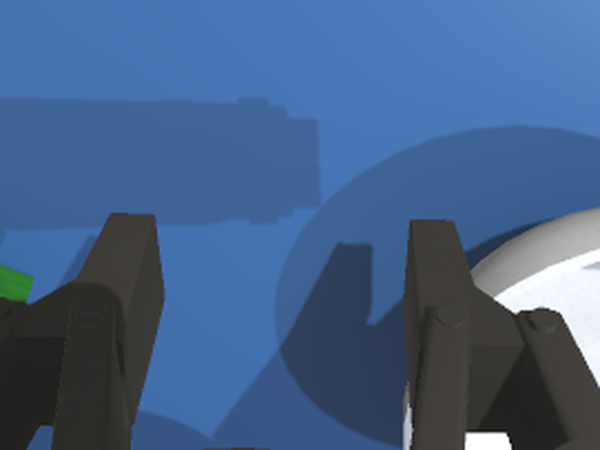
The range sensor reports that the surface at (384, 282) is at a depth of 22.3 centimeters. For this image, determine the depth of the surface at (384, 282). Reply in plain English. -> It's 22.3 centimeters away.
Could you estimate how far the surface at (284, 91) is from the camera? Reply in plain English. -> Depth: 19.1 centimeters.
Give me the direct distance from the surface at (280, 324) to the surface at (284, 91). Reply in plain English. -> It comes to 6.6 centimeters.
